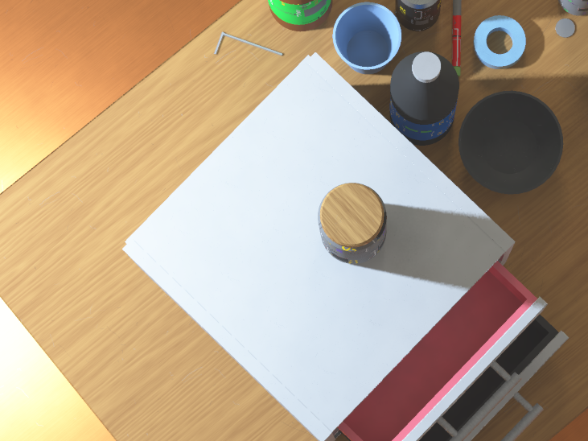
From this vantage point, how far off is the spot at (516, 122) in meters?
2.86 m
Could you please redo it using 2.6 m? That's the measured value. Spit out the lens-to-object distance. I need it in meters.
2.6 m
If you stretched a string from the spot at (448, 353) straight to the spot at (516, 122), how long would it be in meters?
0.28 m
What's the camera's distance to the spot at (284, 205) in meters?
2.41 m
